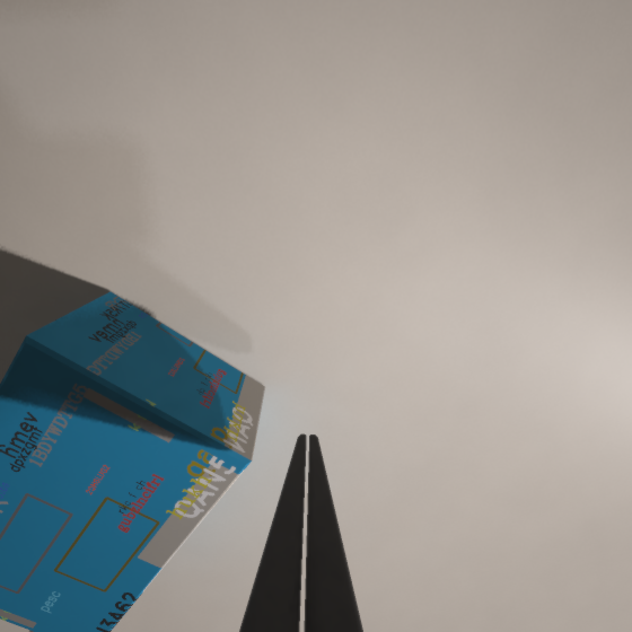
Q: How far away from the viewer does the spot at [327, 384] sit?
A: Approximately 11.3cm.
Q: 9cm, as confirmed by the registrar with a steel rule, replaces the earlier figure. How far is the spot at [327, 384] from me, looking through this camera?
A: The stated value is 9cm.
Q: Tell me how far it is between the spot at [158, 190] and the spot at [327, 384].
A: It comes to 5.8cm.
